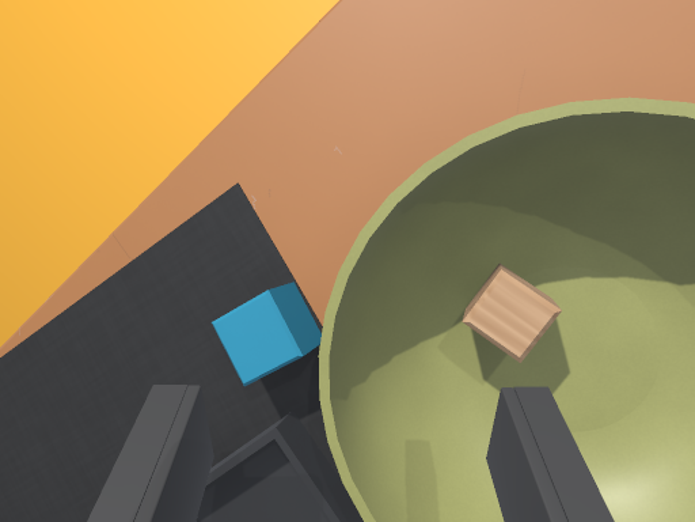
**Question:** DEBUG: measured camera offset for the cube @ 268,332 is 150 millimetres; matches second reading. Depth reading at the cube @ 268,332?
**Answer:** 150 millimetres

